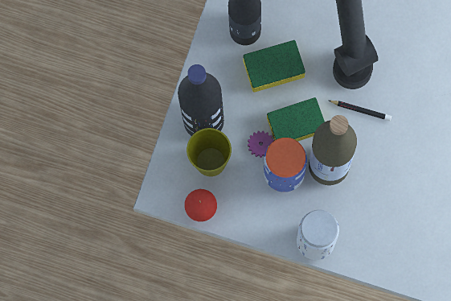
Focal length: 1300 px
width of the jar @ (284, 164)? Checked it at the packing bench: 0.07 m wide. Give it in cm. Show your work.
Real size ≈ 7.0 cm (from the question)
No estimate is needed, so the answer is 7.0 cm.
